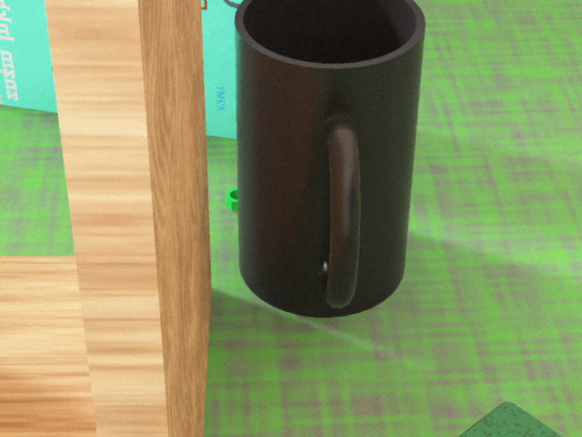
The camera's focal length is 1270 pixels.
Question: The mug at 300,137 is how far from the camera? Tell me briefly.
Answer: Maybe 43.5 cm.

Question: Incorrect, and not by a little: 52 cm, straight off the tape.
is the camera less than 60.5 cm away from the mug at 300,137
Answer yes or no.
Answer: yes

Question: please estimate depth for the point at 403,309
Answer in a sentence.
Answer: The camera is 58.4 cm from the point at 403,309.

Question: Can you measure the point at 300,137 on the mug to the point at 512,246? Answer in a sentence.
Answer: I get 15.3 cm.

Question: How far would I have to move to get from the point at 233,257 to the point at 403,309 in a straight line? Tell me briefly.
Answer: Straight line: 8.7 cm.

